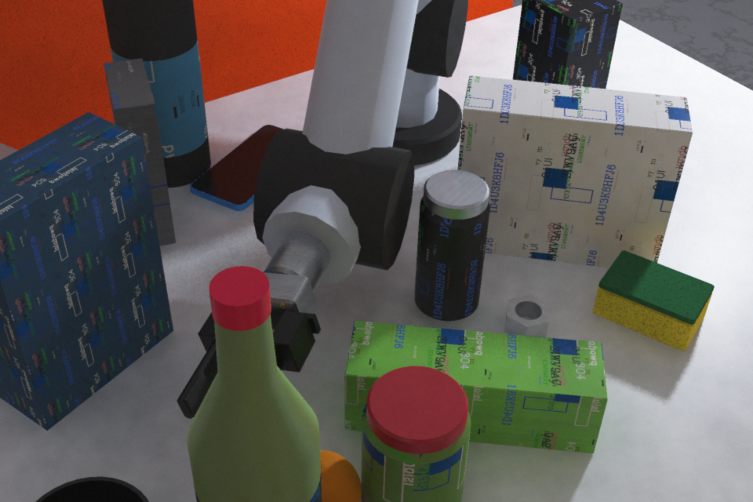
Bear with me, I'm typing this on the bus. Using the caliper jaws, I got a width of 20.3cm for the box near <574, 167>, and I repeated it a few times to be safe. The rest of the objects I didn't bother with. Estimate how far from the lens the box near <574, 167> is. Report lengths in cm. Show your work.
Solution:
True size = 20.3 cm (as stated)
Edges: (458, 163), (677, 185)
Size in pixels = sqrt((677 - 458)**2 + (185 - 163)**2) = 220 px
Focal length ~ 950 px
Distance from the camera = focal length * true size / size in pixels = 950 * 20.3 / 220 = 87.7 cm
